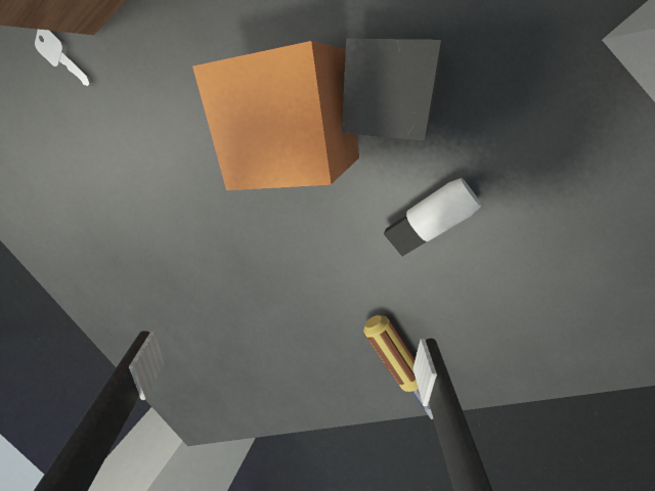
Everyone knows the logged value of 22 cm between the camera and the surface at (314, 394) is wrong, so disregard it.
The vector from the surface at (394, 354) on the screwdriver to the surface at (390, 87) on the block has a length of 16 cm.
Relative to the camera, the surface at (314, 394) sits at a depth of 28 cm.
